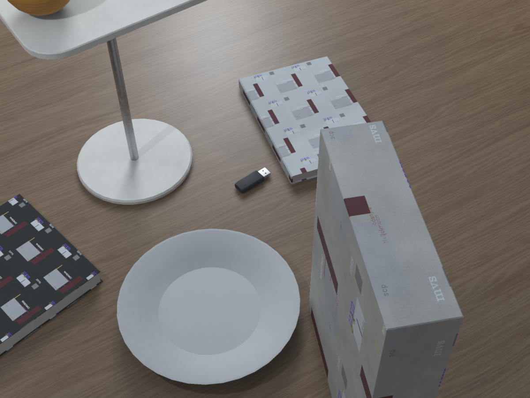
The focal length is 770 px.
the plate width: 20 cm
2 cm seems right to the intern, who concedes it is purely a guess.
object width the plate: 20 cm
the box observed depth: 55 cm
